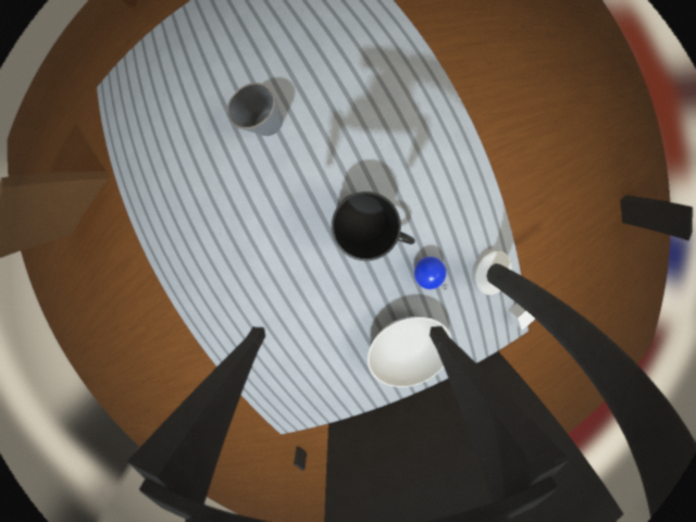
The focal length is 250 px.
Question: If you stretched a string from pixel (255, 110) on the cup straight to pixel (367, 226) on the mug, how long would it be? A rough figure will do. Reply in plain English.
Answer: approx 0.28 meters

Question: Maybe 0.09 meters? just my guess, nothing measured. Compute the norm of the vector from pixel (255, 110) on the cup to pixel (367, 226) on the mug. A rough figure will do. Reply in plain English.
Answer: They're about 0.28 meters apart.

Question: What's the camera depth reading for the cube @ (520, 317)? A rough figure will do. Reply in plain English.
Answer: I'd estimate 0.43 meters.

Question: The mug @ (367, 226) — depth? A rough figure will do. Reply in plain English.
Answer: It's 0.41 meters away.

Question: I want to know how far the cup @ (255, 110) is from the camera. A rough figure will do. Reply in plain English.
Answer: About 0.33 meters from the camera.

